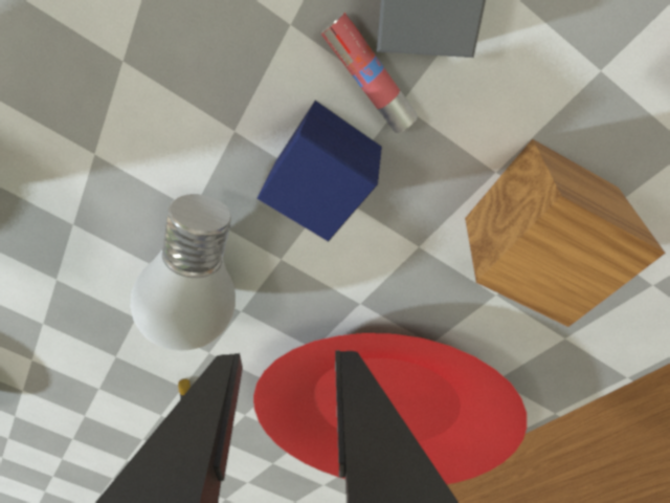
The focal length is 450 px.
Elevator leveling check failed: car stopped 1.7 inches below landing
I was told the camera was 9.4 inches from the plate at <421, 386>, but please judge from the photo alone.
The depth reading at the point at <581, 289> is 6.3 inches.
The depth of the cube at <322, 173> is 6.1 inches.
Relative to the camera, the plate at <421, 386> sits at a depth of 10.5 inches.
